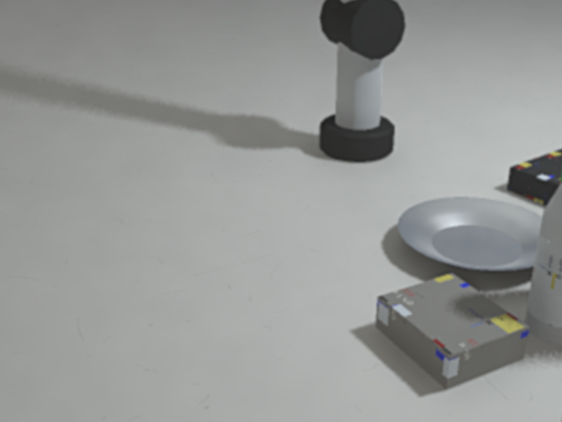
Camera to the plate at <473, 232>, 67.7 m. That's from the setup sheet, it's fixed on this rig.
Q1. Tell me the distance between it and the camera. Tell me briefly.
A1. 67.7 m can't be right. It looks like about 67.7 centimetres.

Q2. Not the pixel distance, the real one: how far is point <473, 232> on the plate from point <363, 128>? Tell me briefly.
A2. Just about 22.2 centimetres.

